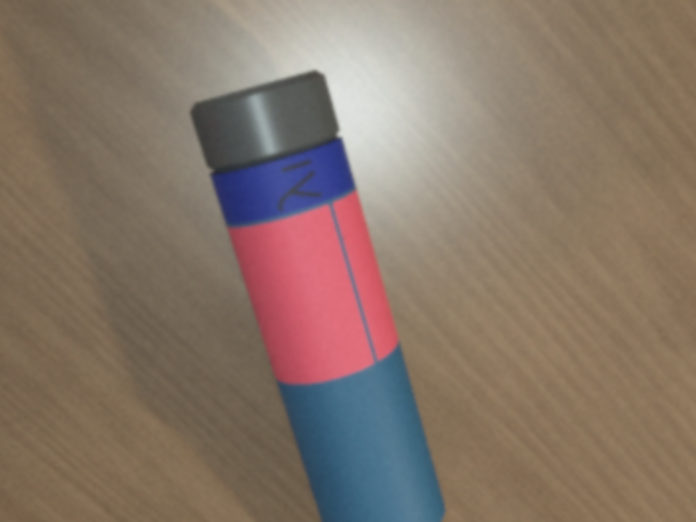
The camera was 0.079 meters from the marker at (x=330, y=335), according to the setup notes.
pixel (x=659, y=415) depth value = 0.096 meters
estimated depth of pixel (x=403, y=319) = 0.093 meters
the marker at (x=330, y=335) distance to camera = 0.079 meters
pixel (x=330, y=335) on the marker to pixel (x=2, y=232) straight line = 0.038 meters
